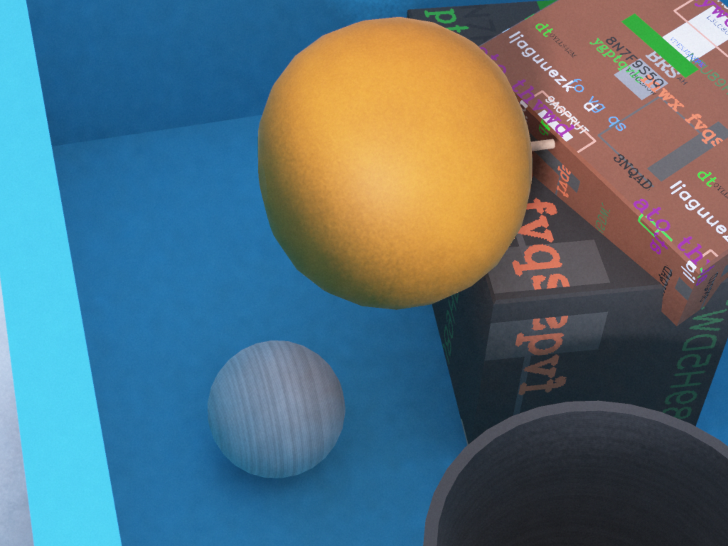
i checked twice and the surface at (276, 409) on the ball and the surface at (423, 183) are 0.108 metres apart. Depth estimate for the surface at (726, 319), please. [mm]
452 millimeters

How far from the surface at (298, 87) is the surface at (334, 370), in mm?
150 millimeters

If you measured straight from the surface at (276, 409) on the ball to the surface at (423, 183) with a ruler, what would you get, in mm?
108 millimeters

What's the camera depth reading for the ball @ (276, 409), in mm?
450 millimeters

